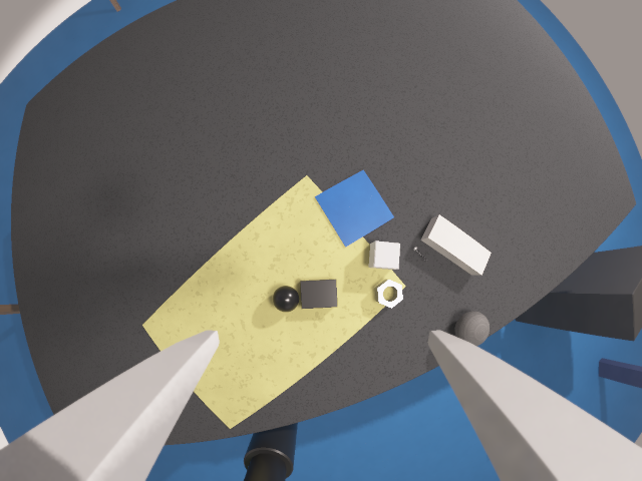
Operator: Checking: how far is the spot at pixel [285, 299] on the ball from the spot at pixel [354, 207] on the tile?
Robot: around 17.9 cm
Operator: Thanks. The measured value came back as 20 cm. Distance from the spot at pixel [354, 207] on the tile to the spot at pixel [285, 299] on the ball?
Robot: 20 cm
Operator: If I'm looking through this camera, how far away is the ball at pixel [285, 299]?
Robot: around 41.1 cm
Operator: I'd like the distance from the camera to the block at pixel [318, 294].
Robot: around 43.2 cm
